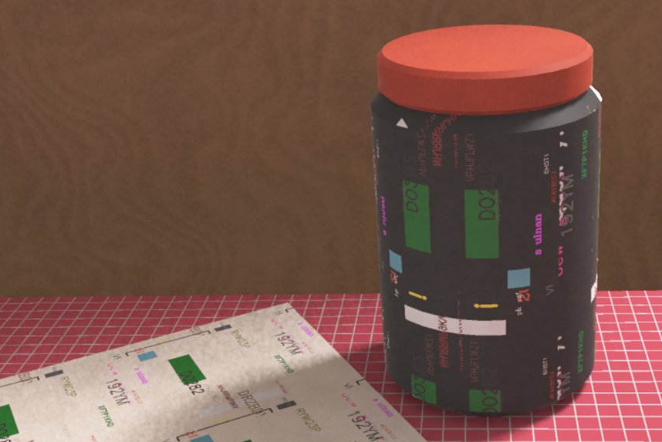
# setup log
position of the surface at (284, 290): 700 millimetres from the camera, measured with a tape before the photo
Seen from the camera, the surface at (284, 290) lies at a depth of 700 millimetres.
